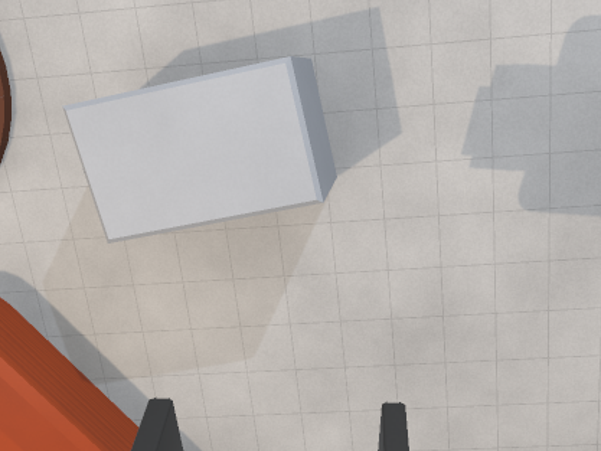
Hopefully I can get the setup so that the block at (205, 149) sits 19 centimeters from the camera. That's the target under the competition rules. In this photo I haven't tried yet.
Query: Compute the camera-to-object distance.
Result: ~16.7 centimeters
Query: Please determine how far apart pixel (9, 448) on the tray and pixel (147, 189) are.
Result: ~14.9 centimeters
